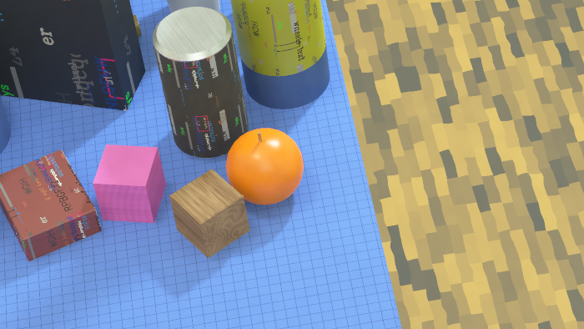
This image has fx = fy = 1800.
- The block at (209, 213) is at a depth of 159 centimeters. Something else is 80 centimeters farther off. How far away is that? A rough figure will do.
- 239 centimeters
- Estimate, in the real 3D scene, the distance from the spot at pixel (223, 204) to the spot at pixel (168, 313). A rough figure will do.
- 11 centimeters
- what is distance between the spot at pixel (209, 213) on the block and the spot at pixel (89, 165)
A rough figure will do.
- 18 centimeters
